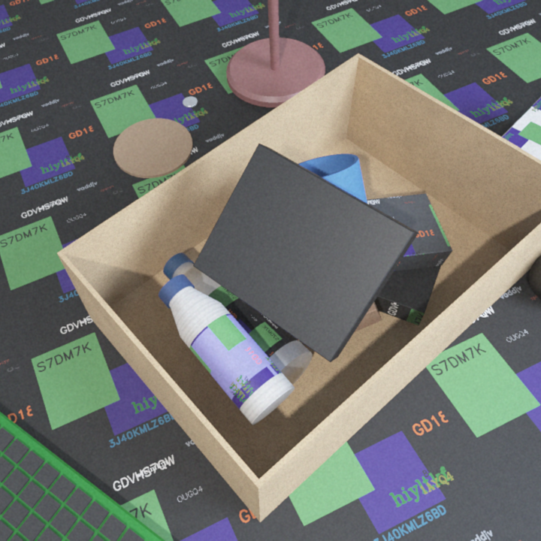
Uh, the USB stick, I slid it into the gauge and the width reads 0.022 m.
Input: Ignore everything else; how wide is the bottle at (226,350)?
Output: approx. 0.043 m
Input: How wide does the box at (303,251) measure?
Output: approx. 0.142 m
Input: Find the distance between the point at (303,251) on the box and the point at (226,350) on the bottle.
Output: approx. 0.1 m
